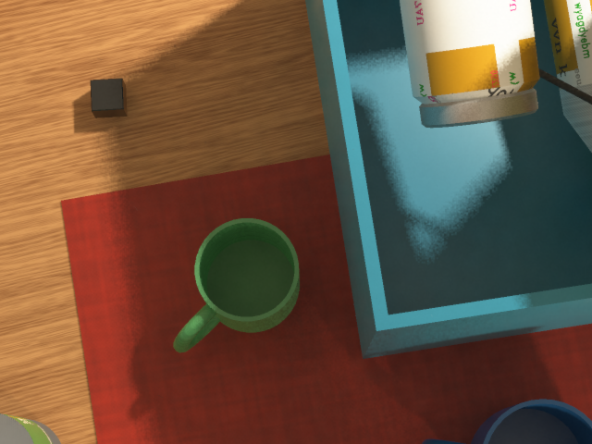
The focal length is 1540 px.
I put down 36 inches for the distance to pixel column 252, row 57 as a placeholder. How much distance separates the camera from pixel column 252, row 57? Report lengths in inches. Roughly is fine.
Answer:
About 45 inches.
